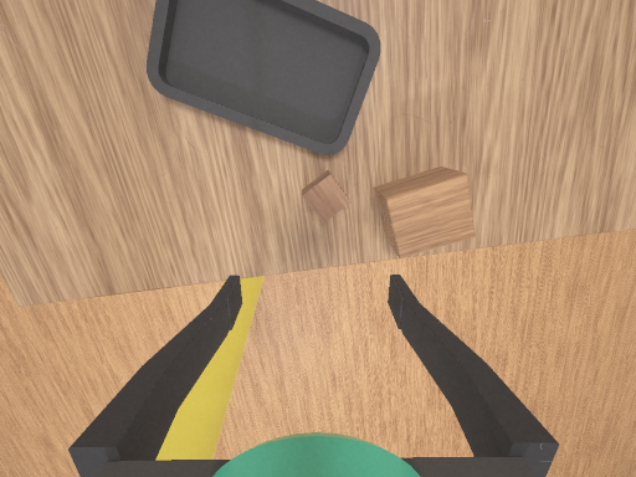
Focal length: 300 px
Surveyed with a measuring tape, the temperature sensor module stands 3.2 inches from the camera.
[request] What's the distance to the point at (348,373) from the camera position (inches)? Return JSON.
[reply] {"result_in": 53.3}
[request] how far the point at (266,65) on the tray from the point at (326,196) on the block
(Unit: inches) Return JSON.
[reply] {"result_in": 3.8}
